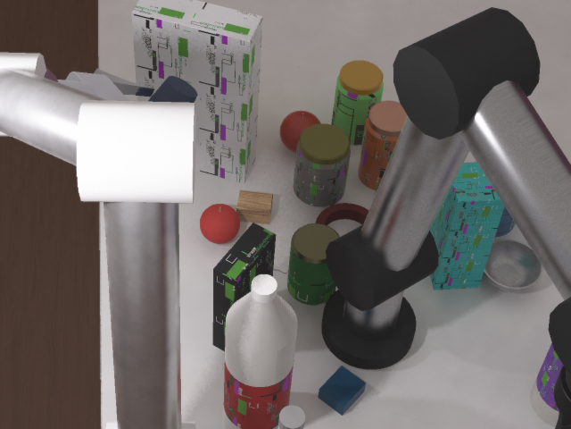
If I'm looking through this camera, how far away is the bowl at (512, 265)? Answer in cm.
170.3 cm

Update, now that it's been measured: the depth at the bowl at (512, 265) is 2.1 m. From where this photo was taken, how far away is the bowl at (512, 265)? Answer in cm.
210 cm

